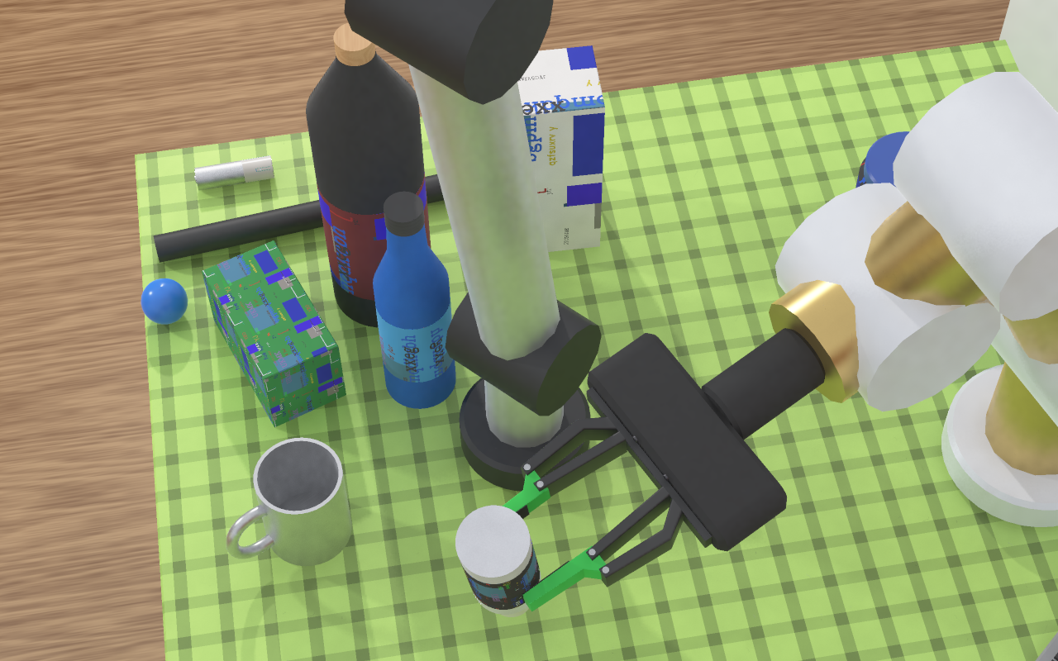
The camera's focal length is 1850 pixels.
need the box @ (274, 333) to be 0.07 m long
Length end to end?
0.14 m

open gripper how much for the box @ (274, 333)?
0.08 m

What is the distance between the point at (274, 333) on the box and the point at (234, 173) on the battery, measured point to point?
0.23 m

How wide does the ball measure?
0.04 m

